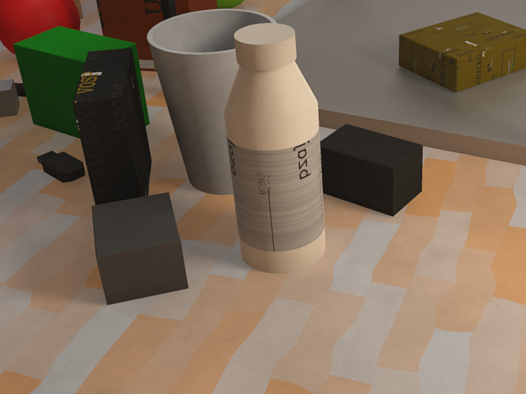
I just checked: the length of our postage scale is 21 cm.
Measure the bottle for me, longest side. 13.4 cm
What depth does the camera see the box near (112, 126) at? 46.3 cm
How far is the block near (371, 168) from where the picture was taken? 48.4 cm
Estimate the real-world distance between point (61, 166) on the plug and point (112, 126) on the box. 9.9 cm
